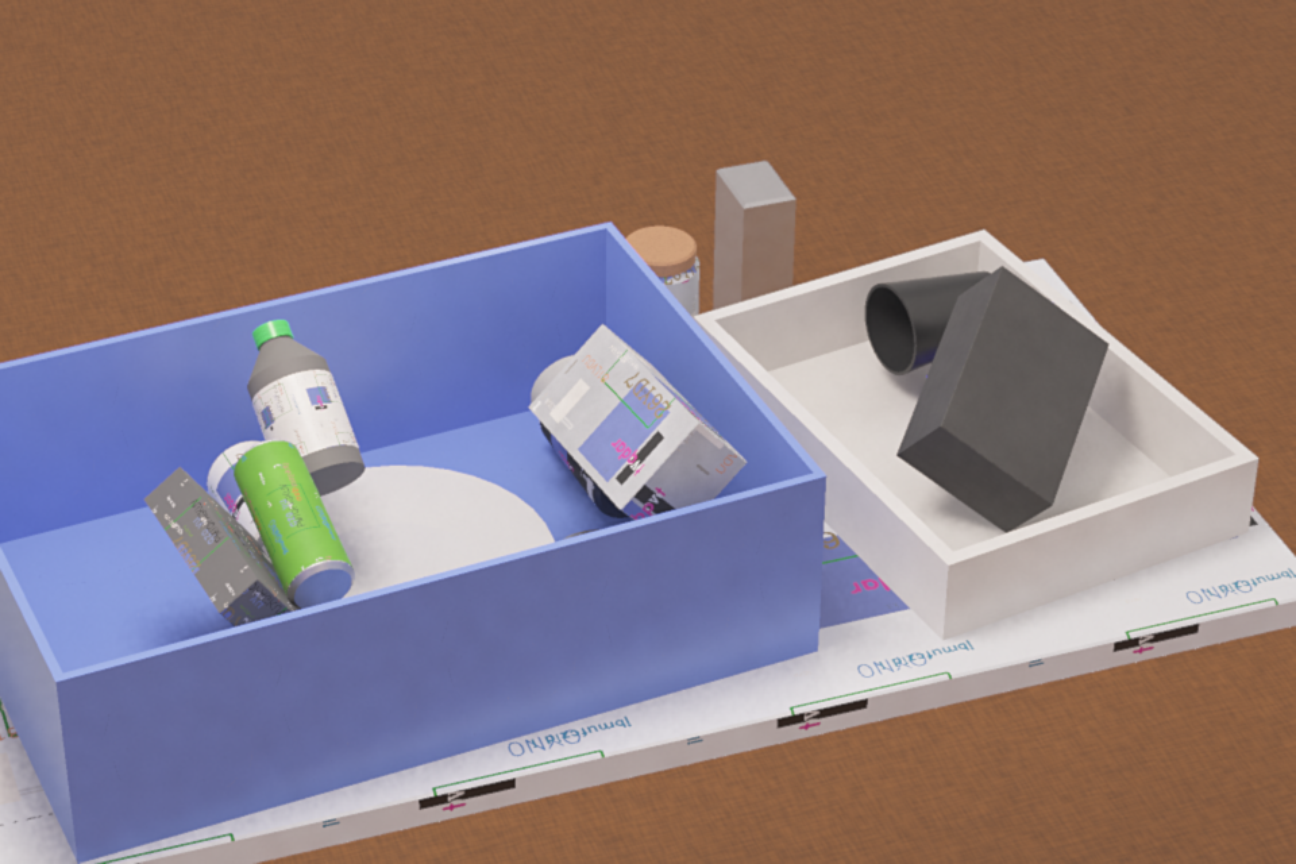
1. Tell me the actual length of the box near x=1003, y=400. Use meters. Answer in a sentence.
The longest visible dimension of the box near x=1003, y=400 is 0.19 metres.
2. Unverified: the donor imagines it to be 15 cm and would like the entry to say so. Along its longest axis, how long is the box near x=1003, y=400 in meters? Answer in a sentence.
The true length of the box near x=1003, y=400, not its pixel size, is 0.19 metres.
